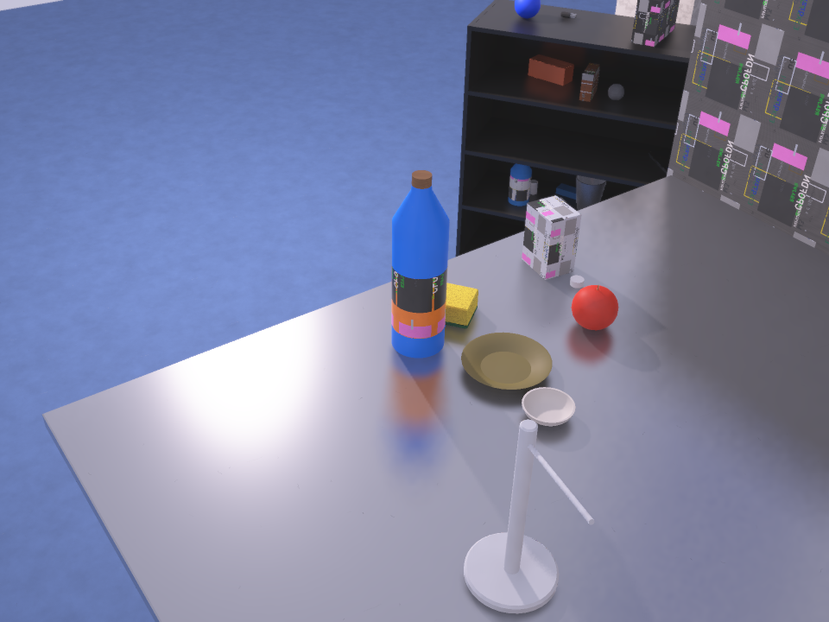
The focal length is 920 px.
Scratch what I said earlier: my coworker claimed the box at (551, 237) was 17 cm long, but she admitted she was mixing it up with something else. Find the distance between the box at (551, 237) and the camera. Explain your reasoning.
Physical size ≈ 15.5 cm
Edge pixels: (547, 279), (555, 195)
Size in pixels = √((555 − 547)² + (279 − 195)²) = 84 px
Distance = focal length × physical size ÷ size in pixels = 920 × 15.5 ÷ 84 = 169.8 cm
